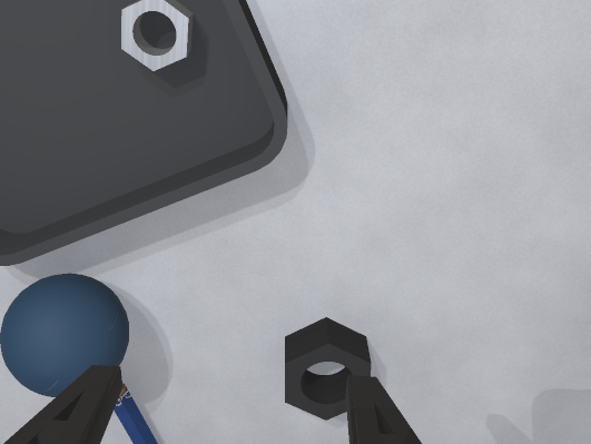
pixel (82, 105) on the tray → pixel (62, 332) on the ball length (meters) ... 0.07
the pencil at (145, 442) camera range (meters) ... 0.26
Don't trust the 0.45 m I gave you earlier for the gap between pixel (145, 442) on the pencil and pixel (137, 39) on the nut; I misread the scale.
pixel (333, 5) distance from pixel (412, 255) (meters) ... 0.09
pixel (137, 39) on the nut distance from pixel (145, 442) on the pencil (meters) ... 0.16
